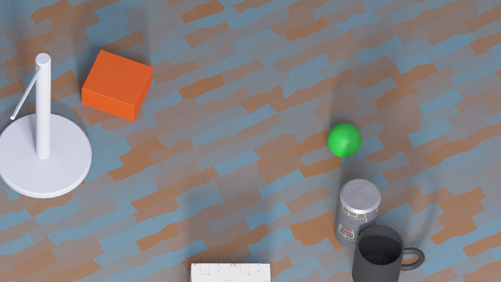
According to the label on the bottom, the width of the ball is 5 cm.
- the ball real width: 5 cm.
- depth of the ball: 478 cm.
